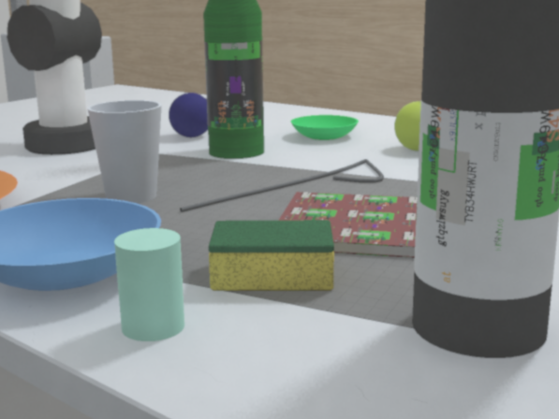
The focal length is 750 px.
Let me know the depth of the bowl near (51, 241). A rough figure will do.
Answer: 66cm
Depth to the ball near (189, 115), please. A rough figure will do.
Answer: 108cm
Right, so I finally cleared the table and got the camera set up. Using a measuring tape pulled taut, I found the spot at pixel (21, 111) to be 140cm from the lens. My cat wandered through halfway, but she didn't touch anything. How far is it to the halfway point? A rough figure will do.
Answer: 70cm
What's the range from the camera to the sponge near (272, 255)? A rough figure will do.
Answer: 59cm
